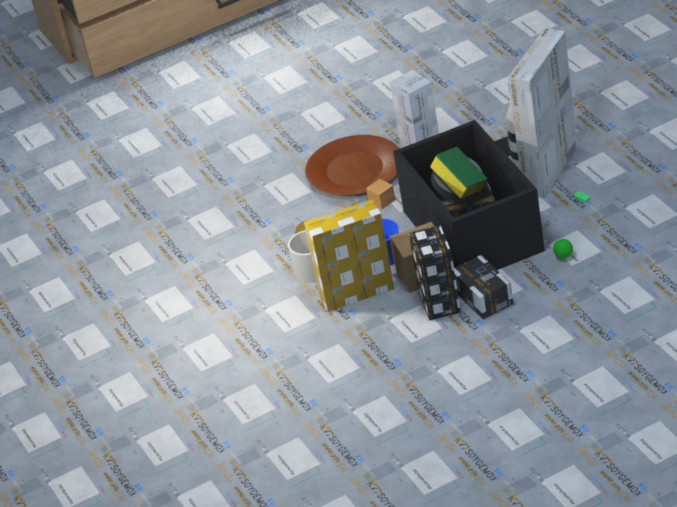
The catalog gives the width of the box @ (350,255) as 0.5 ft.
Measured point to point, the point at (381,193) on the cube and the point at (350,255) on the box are 1 ft apart.
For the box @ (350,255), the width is 0.5 ft.
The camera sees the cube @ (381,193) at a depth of 15.2 ft.
